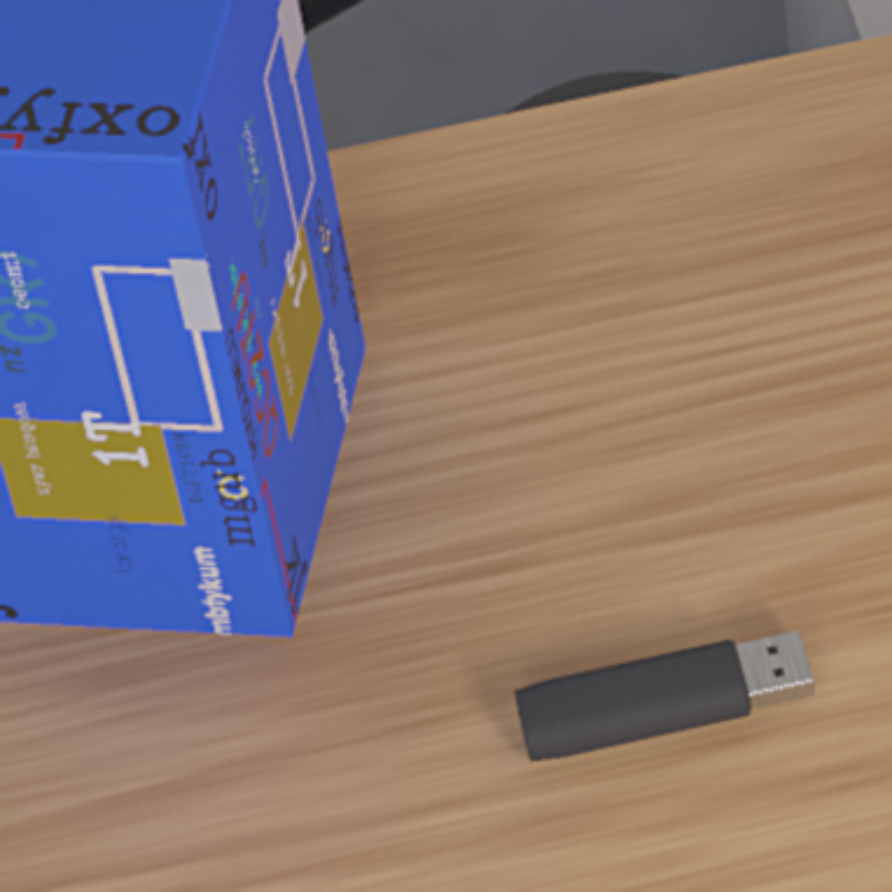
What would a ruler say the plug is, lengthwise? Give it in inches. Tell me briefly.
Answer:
The true length of the plug, not its pixel size, is 2 inches.
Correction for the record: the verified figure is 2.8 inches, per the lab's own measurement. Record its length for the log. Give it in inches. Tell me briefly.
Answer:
The overall length of the plug works out to 2.8 inches.
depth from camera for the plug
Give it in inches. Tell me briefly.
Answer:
The plug has a depth from the camera of 44.3 inches.
